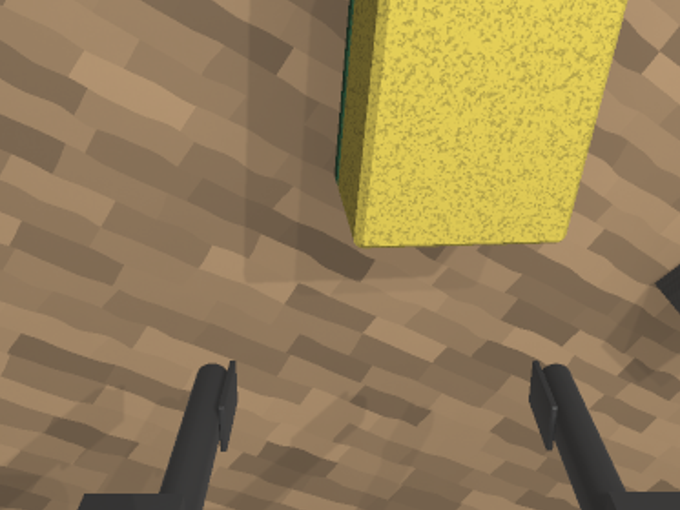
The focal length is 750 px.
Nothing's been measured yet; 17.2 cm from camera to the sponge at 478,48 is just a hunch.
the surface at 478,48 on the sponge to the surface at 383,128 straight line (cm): 2.7
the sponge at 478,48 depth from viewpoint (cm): 15.7
